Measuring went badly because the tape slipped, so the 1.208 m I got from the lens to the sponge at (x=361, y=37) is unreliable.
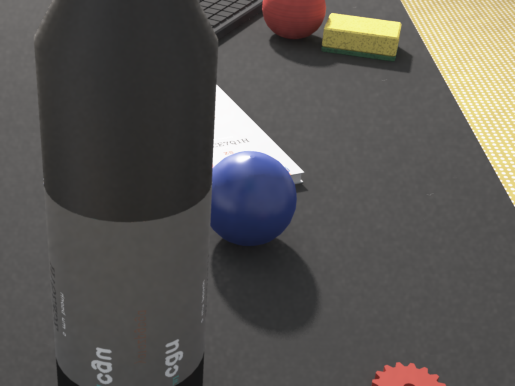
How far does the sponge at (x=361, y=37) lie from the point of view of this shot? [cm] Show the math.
Real span ~ 9.0 cm
Endpoints: (323, 31), (398, 42)
Apparent span = sqrt((398 - 323)**2 + (42 - 31)**2) = 76 px
Focal length ~ 860 px
Depth = focal length * real span / apparent span = 860 * 9.0 / 76 = 101.8 cm
